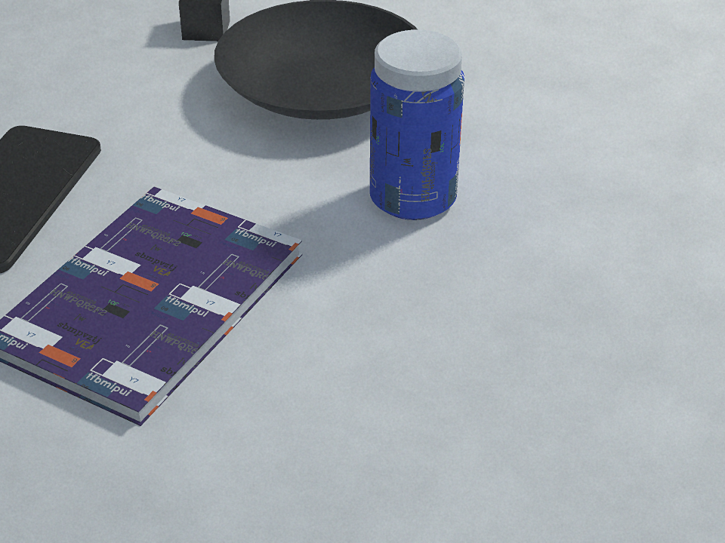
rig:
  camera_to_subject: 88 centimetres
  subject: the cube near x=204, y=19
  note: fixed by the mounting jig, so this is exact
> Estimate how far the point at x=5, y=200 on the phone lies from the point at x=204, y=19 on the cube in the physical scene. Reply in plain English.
A string stretched from the point at x=204, y=19 on the cube to the point at x=5, y=200 on the phone would measure 21.9 centimetres.
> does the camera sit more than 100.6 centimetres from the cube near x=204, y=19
No
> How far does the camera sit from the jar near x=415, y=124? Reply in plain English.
The camera sees the jar near x=415, y=124 at a depth of 68.6 centimetres.
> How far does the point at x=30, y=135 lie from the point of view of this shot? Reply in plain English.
The point at x=30, y=135 sits 78.9 centimetres from the camera.
